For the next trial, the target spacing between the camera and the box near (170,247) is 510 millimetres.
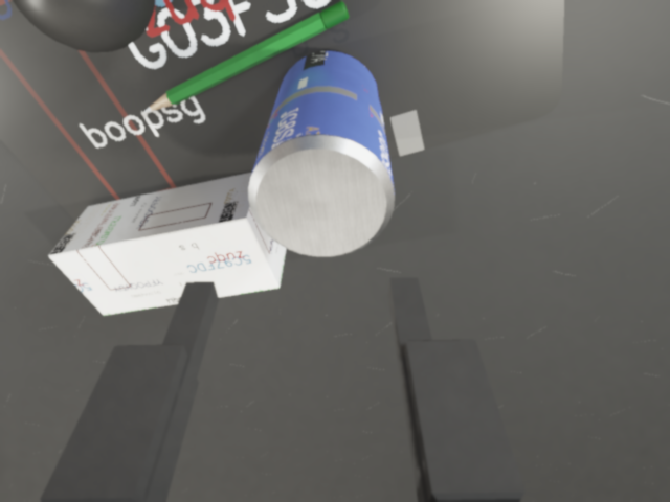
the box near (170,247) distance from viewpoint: 283 millimetres.
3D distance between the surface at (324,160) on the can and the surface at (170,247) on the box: 160 millimetres.
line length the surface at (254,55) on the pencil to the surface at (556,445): 653 millimetres.
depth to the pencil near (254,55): 250 millimetres.
